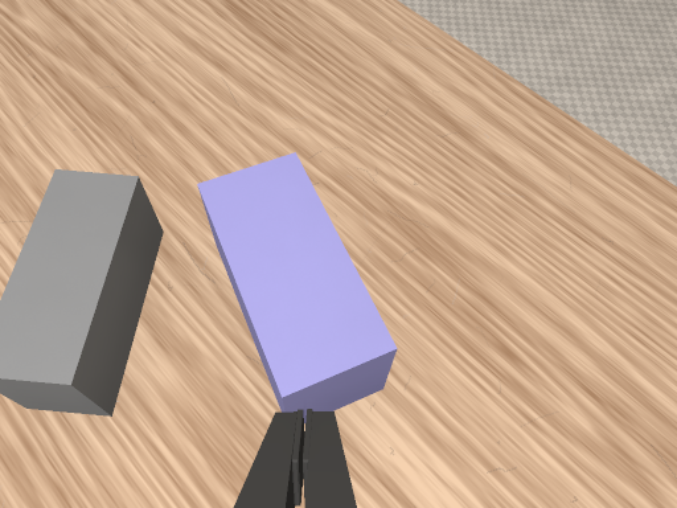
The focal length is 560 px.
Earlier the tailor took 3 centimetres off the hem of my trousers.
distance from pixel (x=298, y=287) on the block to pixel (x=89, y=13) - 27 centimetres
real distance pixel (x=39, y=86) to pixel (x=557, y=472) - 35 centimetres
